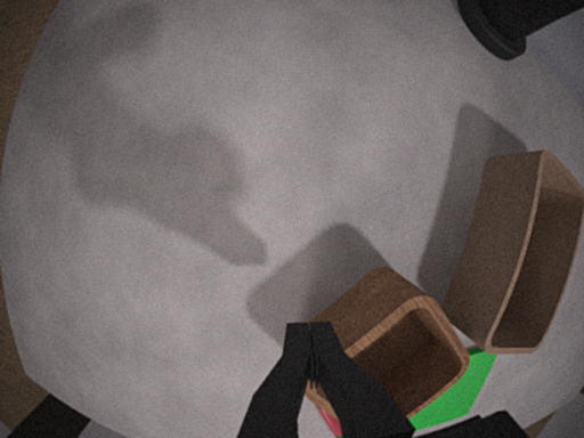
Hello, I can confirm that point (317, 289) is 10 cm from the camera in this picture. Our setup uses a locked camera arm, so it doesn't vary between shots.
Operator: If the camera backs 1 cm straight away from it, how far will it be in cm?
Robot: 11 cm
